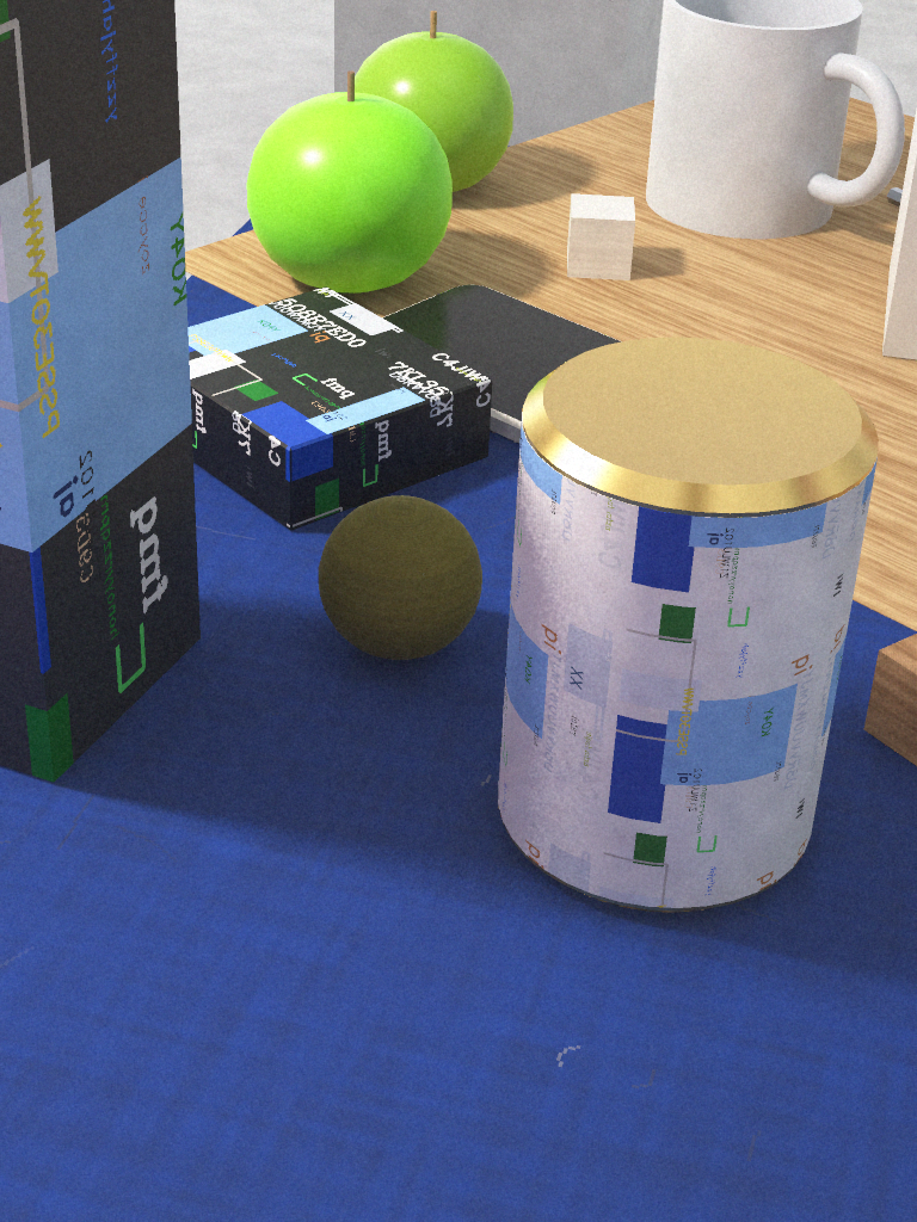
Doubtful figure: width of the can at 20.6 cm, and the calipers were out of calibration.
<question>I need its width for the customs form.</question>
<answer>about 7.2 cm</answer>
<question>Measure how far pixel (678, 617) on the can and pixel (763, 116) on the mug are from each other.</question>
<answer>about 40.3 cm</answer>
